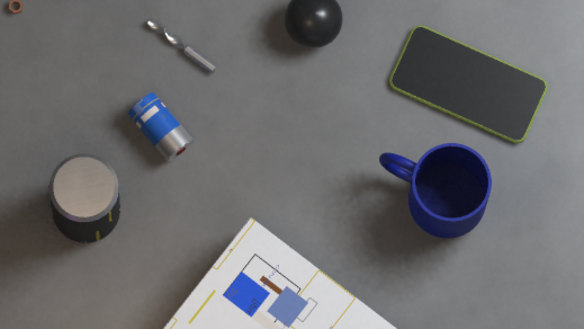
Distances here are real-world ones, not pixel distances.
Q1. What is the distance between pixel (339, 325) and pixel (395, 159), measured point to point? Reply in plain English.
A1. Around 0.17 m, point to point.

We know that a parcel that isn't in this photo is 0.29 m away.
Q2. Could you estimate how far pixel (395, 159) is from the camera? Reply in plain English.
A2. That's 5.23 m.

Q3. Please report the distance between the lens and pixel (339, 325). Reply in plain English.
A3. Looks like 5.22 m.

